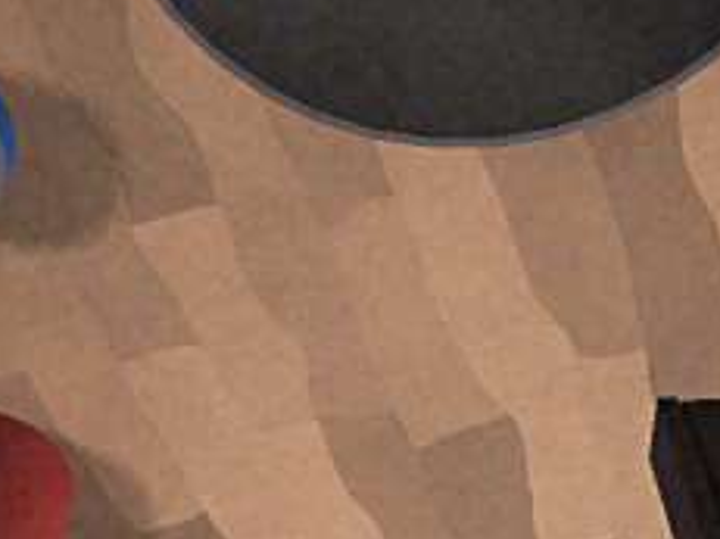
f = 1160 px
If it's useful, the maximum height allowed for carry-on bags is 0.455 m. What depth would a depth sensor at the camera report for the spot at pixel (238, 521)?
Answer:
Approx. 0.491 m.
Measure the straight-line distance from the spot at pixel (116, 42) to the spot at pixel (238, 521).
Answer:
Approx. 0.215 m.
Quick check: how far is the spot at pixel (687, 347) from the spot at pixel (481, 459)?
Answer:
Approx. 0.092 m.
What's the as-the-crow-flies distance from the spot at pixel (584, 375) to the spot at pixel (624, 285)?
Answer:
Approx. 0.043 m.
